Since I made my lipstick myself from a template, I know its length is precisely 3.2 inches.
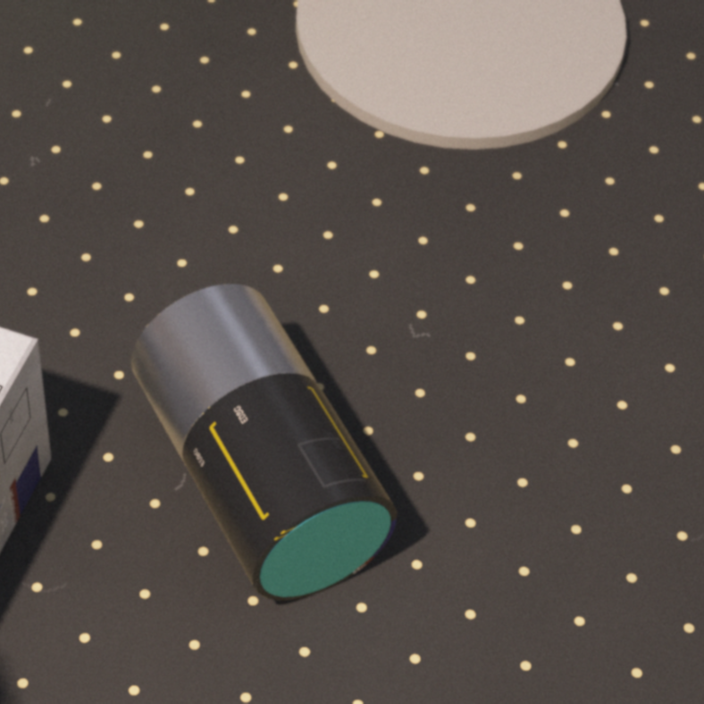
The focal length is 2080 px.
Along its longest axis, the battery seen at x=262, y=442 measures 2.7 inches.
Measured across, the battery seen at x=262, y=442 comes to 1.3 inches.
